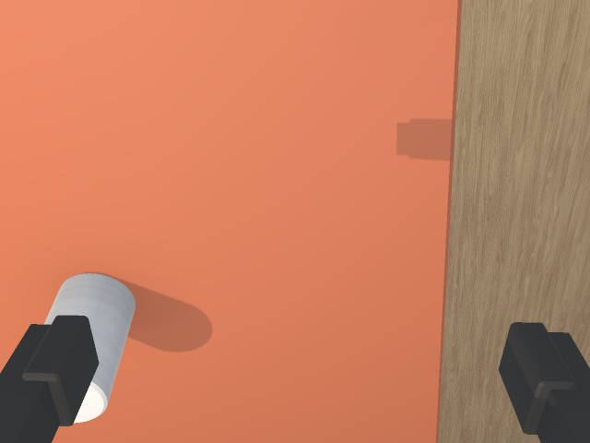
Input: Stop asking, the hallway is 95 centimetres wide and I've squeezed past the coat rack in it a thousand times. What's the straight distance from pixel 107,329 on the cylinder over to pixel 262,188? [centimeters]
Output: The distance is about 9.6 centimetres.
